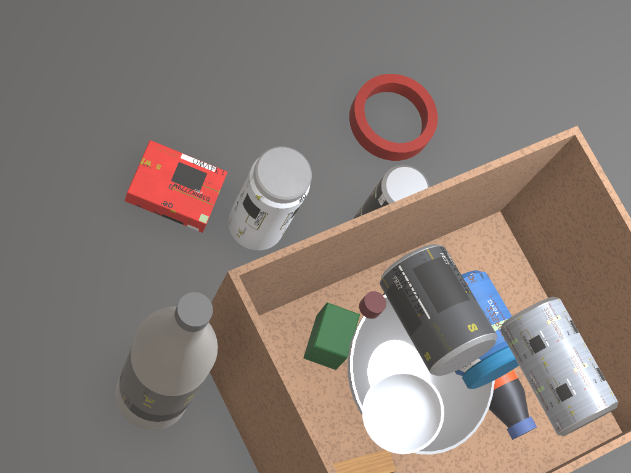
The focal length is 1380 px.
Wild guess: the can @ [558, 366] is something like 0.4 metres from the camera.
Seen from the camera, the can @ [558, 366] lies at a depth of 1.3 metres.
